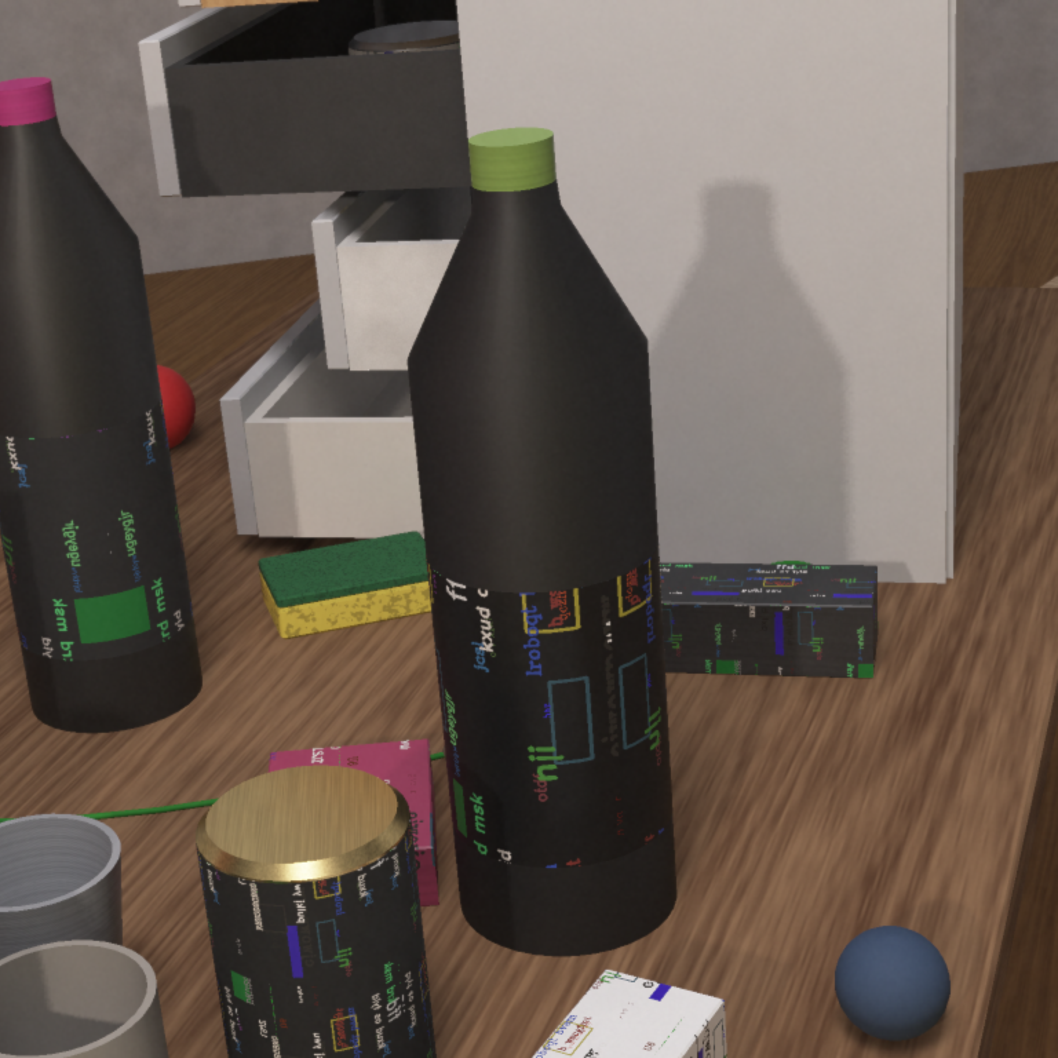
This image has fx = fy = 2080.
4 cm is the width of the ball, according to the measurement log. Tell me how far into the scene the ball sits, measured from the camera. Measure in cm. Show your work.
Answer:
True size ≈ 4.0 cm (from the question)
Edges: (835, 982), (949, 982)
Size in pixels = 949 - 835 = 114 px
Depth = focal length · true size / size in pixels = 2080 · 4.0 / 114 = 73.0 cm
